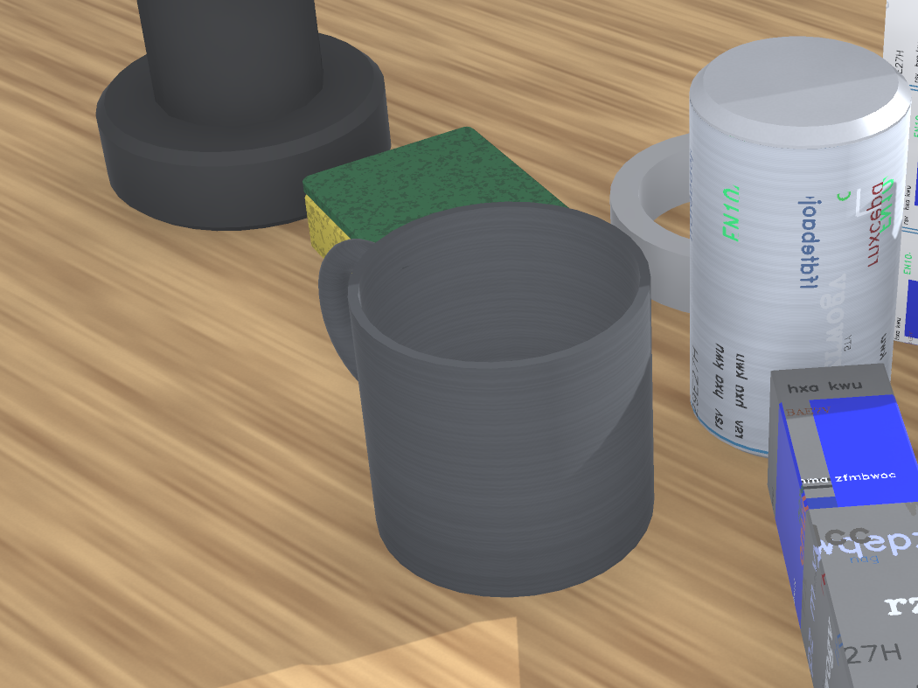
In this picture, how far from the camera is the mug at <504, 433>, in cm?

52.7 cm

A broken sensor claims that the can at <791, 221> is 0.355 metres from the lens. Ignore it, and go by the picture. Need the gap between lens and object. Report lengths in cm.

55.5 cm

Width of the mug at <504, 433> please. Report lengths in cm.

8.7 cm

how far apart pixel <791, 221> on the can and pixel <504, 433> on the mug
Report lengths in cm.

10.6 cm

